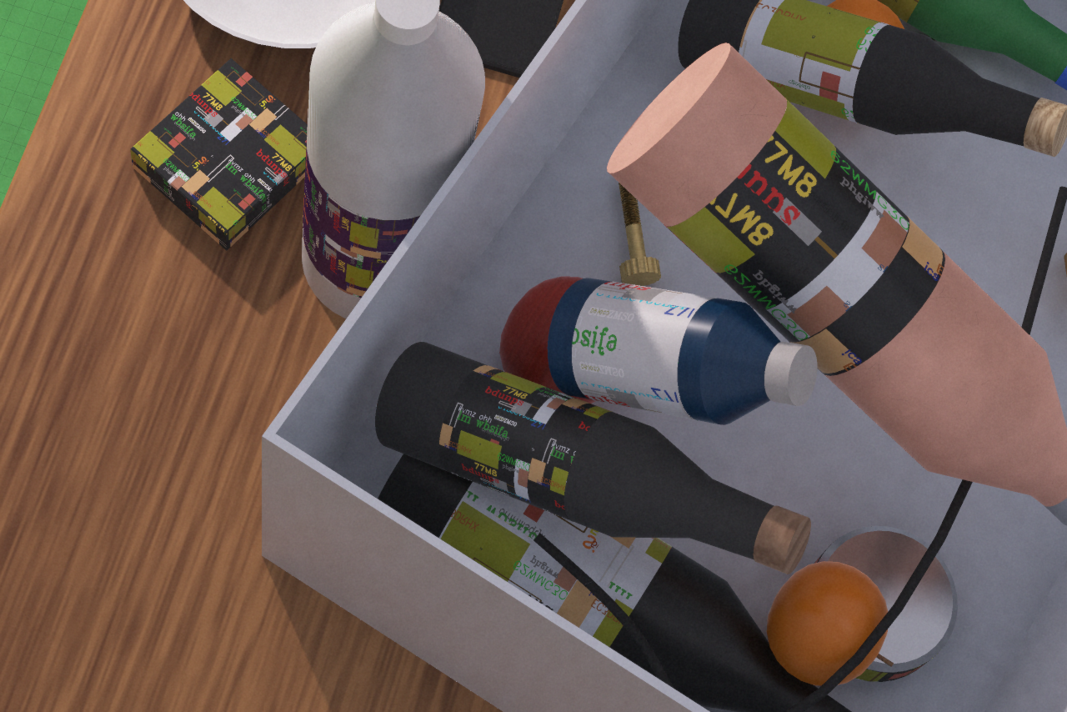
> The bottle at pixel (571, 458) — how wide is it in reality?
~0.059 m
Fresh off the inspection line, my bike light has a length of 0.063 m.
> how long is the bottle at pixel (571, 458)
~0.236 m
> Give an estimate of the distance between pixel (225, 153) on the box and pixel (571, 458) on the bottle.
~0.328 m
